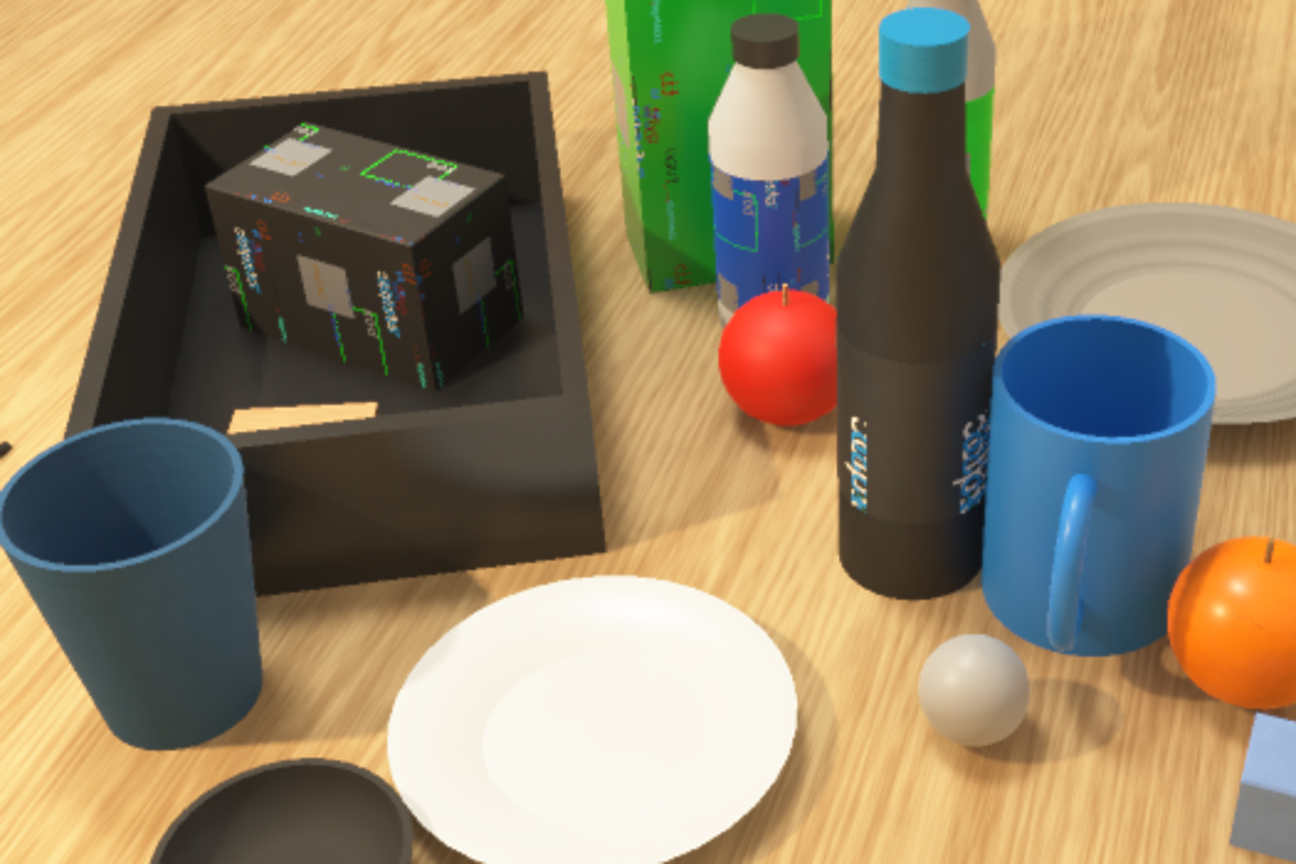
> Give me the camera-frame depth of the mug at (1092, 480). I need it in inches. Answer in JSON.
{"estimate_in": 24}
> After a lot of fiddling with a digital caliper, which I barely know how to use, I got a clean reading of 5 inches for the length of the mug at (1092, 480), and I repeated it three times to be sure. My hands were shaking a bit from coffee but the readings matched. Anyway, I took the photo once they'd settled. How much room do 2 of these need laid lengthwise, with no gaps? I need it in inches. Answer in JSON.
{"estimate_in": 10}
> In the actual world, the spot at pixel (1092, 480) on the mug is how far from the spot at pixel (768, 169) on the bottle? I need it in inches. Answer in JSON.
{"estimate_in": 9}
